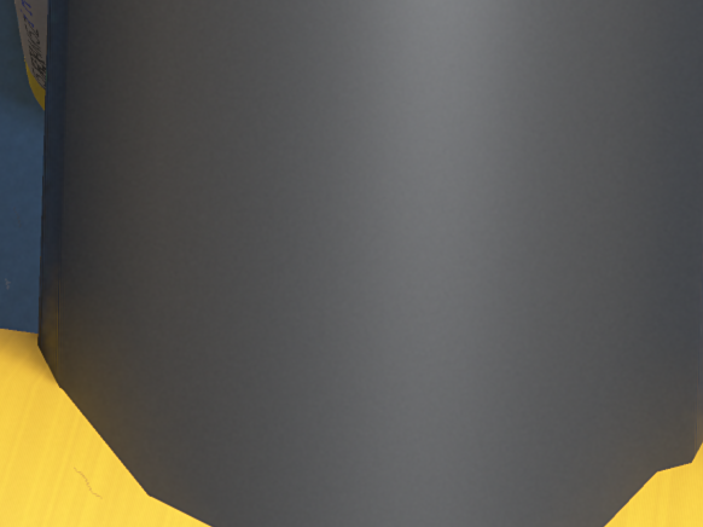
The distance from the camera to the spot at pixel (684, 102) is 40 centimetres.
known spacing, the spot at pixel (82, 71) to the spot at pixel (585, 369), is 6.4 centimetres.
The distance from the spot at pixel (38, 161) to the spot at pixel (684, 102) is 62.9 centimetres.
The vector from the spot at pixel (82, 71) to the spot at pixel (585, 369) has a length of 6.4 centimetres.
